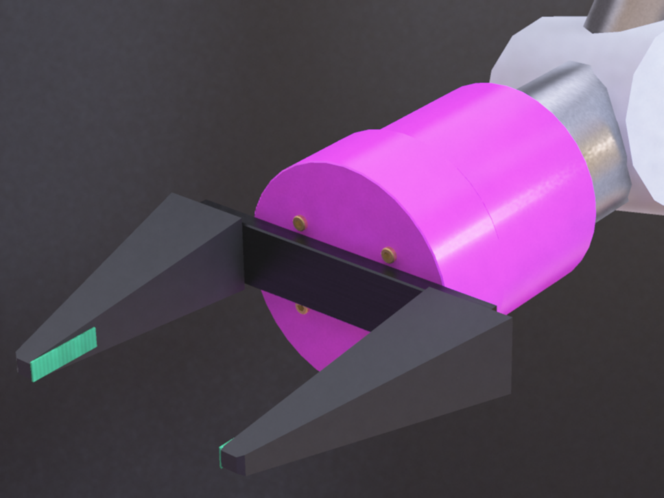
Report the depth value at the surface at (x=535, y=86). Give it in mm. 715 mm
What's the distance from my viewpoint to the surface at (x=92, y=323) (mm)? 622 mm
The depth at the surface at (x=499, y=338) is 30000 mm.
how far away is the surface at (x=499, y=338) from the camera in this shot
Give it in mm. About 604 mm, going by the photo. Is 30000 mm a typo?
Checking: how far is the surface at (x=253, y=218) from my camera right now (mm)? 665 mm
